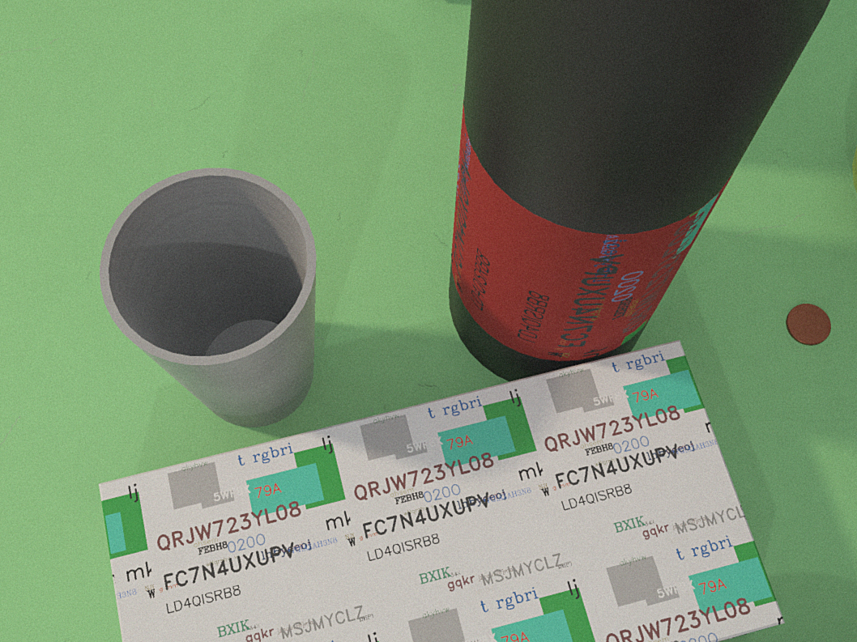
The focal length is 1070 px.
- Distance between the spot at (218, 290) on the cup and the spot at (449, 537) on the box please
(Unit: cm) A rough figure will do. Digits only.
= 14
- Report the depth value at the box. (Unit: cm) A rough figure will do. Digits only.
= 39
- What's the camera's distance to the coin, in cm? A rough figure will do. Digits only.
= 47
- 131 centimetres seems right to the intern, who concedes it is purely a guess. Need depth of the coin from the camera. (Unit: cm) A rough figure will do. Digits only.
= 47
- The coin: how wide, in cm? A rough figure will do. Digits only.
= 2
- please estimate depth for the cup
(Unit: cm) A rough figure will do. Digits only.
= 44
